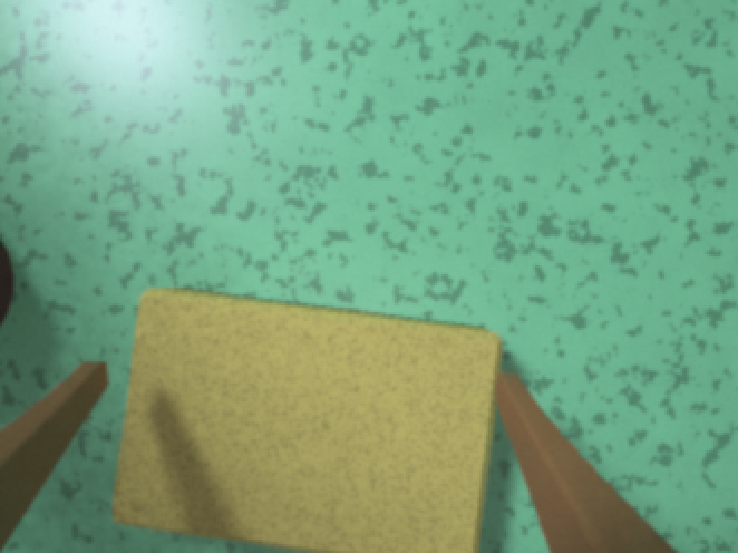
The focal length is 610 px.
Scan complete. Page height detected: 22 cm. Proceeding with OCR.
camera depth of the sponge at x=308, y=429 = 17 cm
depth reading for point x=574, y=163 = 19 cm
